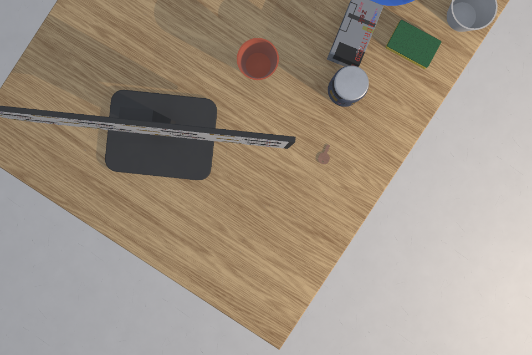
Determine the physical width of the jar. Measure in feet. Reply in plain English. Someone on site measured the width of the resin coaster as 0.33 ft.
I'd say 0.2 ft.
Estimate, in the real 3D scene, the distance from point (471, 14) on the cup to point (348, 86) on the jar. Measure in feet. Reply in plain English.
It's about 1.1 ft.
